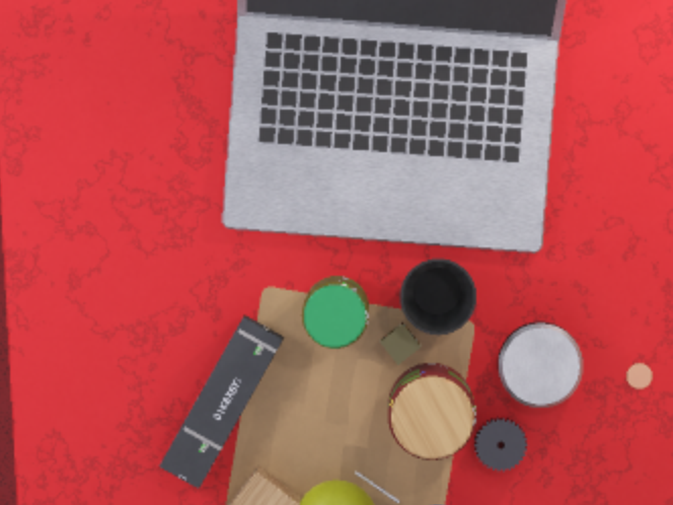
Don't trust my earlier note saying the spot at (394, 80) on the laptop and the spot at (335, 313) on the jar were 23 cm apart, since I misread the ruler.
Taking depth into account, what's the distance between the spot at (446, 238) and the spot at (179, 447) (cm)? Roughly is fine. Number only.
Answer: 34
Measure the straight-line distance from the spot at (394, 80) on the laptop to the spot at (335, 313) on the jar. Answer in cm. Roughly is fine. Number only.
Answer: 25
